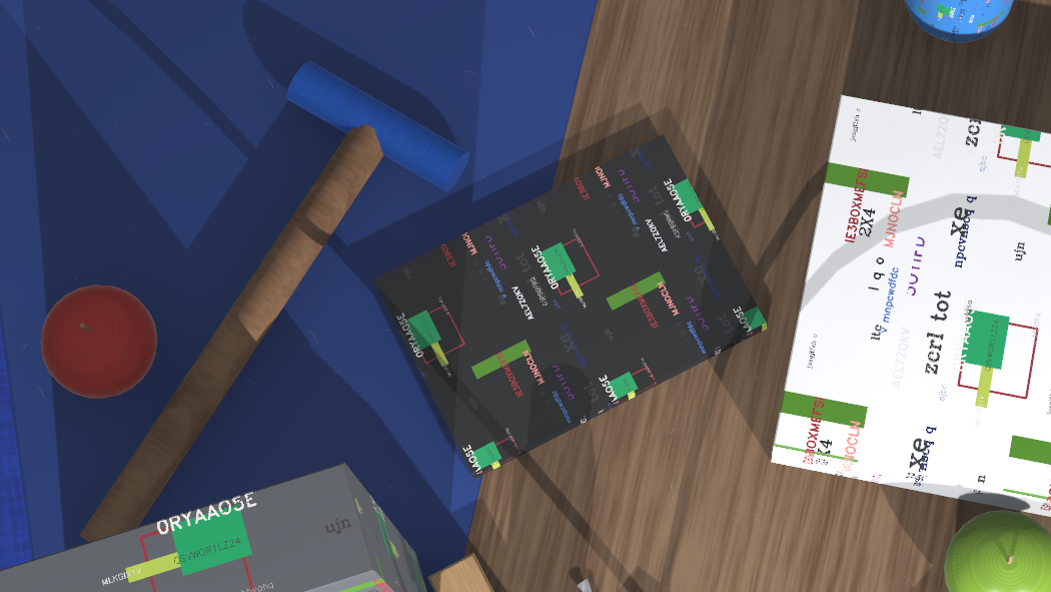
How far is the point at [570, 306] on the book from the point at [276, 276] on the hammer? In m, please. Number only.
0.17

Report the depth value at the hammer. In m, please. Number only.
1.42

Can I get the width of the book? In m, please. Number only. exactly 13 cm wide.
0.13

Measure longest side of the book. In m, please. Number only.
0.19

